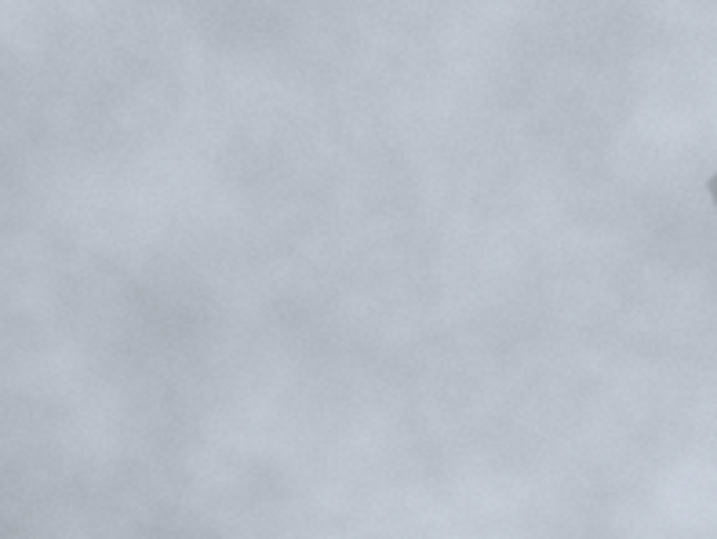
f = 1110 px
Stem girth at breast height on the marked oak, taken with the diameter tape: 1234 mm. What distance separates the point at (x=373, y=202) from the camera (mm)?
272
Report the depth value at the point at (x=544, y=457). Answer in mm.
285
